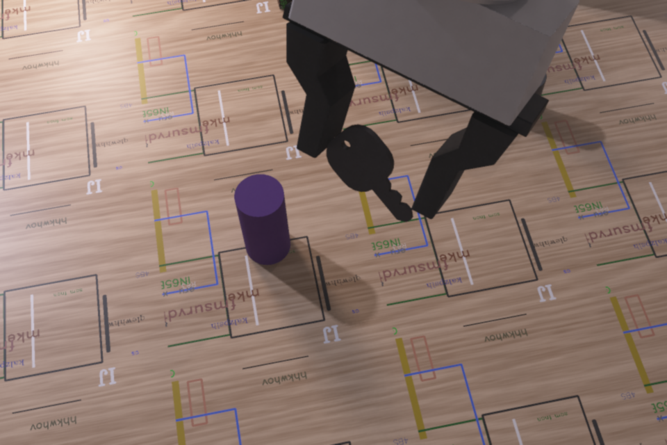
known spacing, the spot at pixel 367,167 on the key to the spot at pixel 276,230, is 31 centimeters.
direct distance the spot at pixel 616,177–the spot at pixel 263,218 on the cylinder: 31 centimeters.
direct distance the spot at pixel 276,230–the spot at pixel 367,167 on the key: 31 centimeters.
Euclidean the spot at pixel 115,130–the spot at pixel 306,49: 48 centimeters.
